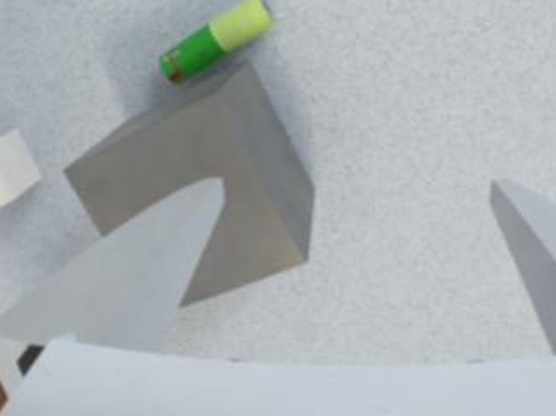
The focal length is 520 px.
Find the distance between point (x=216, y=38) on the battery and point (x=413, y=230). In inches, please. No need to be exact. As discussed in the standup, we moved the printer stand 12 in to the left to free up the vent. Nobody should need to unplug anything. approximately 7 in
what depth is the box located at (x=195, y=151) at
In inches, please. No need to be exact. approximately 9 in
